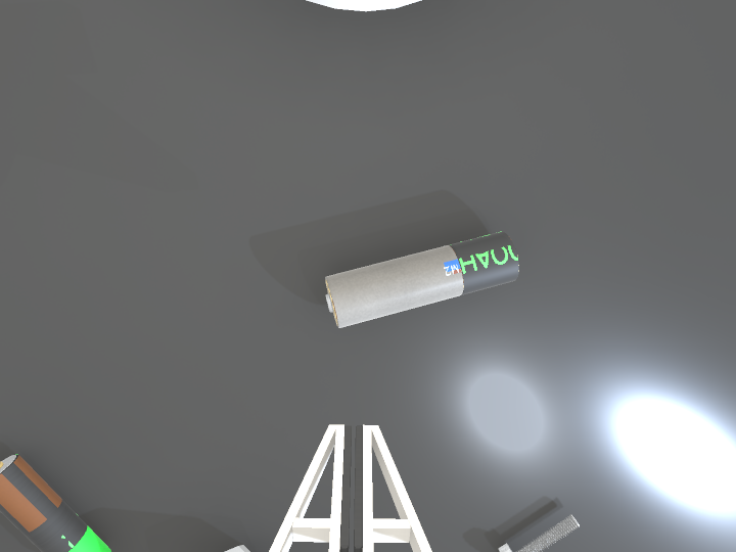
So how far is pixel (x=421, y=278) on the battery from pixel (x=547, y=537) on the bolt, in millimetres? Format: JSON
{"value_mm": 135}
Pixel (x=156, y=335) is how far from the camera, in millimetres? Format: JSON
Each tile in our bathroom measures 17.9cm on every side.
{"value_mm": 177}
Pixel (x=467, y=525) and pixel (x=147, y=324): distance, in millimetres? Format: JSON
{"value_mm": 156}
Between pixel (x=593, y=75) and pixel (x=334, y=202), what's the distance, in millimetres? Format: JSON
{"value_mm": 102}
